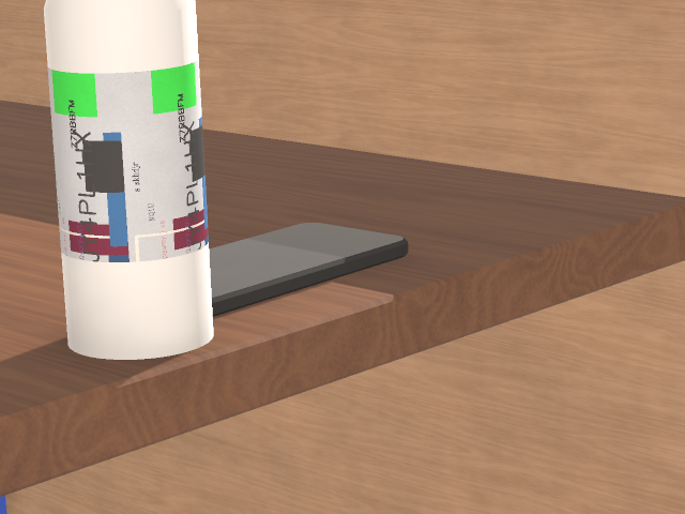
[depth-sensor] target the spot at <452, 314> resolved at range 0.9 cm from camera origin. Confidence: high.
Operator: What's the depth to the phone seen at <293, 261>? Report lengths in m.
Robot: approx. 0.907 meters
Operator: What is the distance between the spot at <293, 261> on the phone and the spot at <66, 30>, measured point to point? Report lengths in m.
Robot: approx. 0.185 meters
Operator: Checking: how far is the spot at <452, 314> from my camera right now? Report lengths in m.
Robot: About 0.904 meters, going by the photo. Is 0.9 cm a typo?
